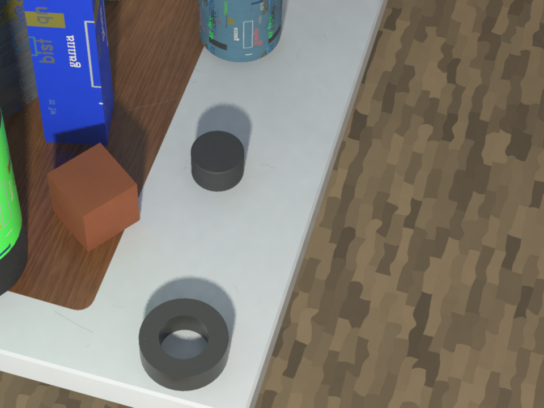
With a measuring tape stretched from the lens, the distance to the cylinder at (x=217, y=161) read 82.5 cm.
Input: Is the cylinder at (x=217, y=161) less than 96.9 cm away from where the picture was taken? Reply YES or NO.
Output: YES
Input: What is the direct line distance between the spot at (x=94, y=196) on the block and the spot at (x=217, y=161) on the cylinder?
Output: 7.3 cm
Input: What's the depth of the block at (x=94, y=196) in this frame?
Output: 79.1 cm
